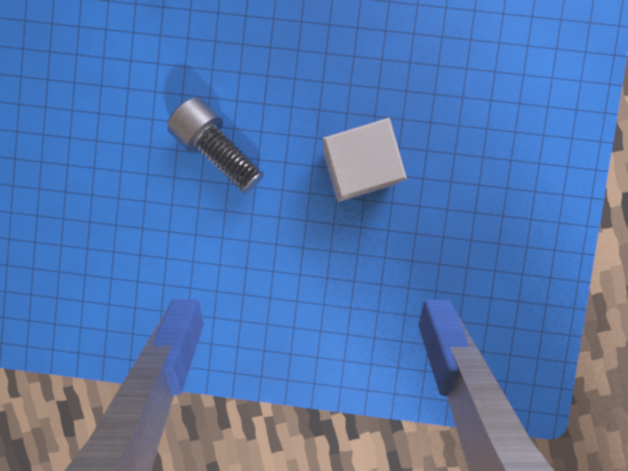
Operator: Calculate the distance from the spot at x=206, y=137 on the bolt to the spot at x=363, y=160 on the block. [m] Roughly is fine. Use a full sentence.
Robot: A string stretched from the spot at x=206, y=137 on the bolt to the spot at x=363, y=160 on the block would measure 0.1 m.
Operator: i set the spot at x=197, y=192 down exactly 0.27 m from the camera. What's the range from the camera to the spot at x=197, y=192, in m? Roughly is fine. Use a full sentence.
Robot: The camera is separated from the spot at x=197, y=192 by 0.27 m.
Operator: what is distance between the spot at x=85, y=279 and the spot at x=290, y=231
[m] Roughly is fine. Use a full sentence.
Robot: The segment joining the spot at x=85, y=279 and the spot at x=290, y=231 has a length of 0.16 m.
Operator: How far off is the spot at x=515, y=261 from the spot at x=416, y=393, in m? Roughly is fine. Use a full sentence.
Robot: The Euclidean distance from the spot at x=416, y=393 to the spot at x=515, y=261 measures 0.12 m.
